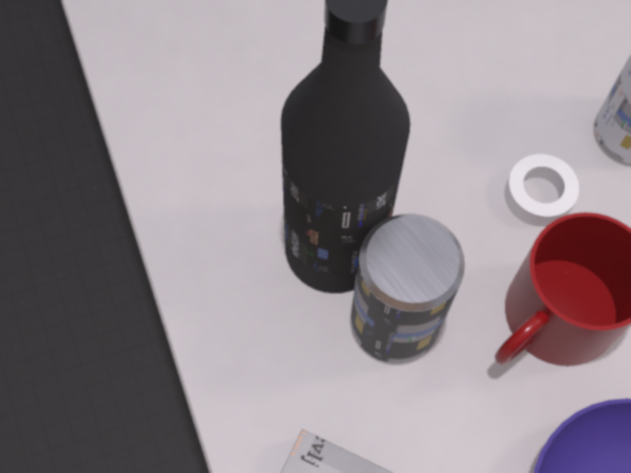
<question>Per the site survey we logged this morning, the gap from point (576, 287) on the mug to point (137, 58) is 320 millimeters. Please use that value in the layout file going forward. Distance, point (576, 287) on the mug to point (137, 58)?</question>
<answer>320 millimeters</answer>
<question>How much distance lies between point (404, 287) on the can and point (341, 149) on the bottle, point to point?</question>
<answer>approximately 85 millimeters</answer>
